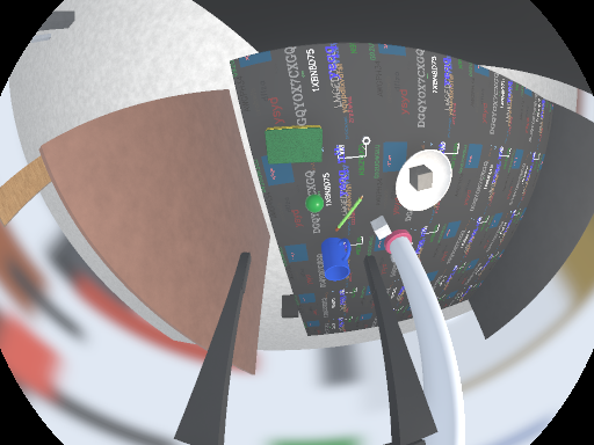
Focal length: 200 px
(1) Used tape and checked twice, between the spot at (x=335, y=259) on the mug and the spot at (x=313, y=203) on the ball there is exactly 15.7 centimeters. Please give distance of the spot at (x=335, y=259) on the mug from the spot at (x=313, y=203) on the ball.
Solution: 15.7 centimeters, going by the figure you gave.
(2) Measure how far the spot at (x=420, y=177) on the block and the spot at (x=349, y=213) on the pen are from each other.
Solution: I get 19.9 centimeters.
